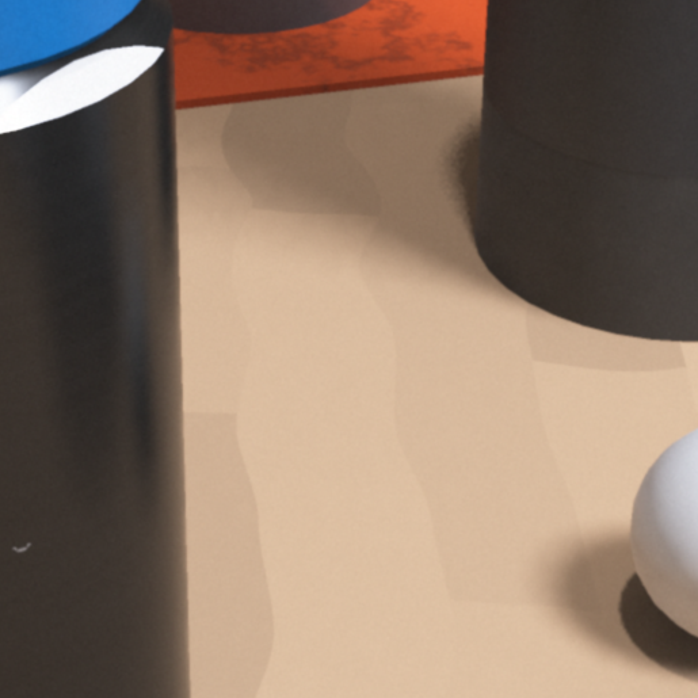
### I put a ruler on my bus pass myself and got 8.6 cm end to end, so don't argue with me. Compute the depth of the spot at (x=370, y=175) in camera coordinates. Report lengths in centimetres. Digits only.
54.1

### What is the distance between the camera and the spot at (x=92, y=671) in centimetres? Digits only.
32.8

